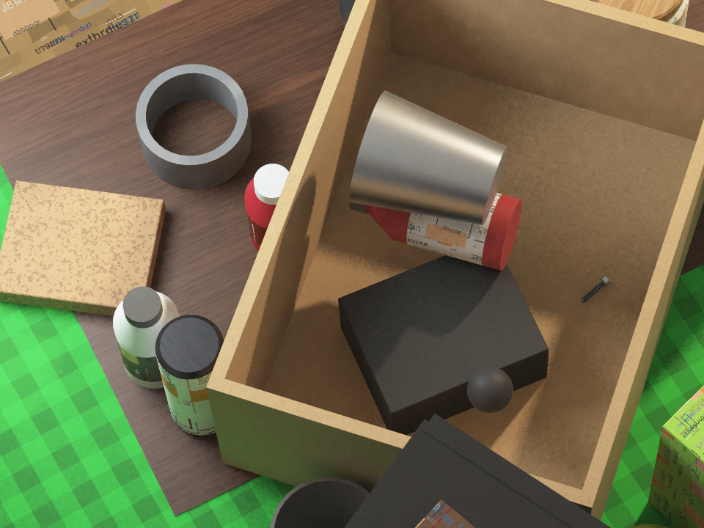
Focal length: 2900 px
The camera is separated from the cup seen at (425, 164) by 2.2 m.
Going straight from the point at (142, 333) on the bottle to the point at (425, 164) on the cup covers 0.26 m.
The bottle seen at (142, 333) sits 2.26 m from the camera.
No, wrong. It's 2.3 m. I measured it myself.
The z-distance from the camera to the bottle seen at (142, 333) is 2.3 m.
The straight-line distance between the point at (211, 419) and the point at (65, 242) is 0.21 m.
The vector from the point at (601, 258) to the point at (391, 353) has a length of 0.22 m.
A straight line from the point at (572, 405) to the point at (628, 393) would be 0.18 m long.
